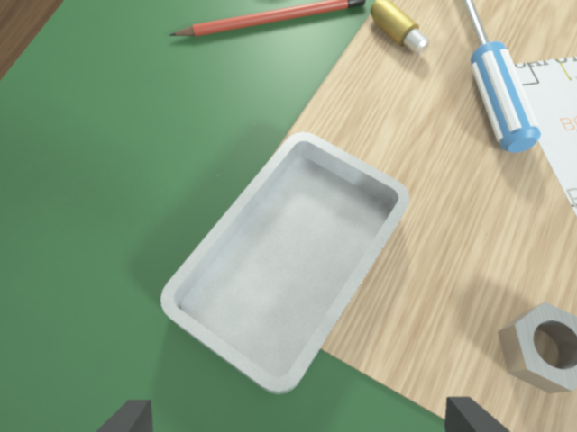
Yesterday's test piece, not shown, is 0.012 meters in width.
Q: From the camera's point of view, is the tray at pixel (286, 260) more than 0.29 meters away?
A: no
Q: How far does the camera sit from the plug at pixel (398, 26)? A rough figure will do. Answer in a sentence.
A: The camera sees the plug at pixel (398, 26) at a depth of 0.27 meters.
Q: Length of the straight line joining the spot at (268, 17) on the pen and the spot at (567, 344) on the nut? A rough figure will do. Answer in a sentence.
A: The straight-line distance between the spot at (268, 17) on the pen and the spot at (567, 344) on the nut is 0.25 meters.
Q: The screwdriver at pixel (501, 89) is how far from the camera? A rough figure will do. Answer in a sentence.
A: The screwdriver at pixel (501, 89) is at a depth of 0.24 meters.
